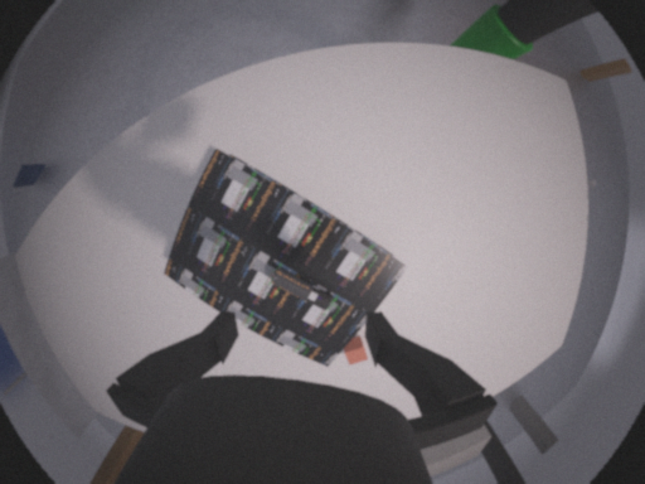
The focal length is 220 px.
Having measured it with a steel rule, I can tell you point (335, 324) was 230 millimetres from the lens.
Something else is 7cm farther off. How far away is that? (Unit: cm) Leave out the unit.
30

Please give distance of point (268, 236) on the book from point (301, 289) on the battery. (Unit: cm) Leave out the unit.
5.8

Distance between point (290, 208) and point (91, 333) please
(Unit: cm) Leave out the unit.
56.1

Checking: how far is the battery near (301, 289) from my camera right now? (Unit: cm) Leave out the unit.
20.2

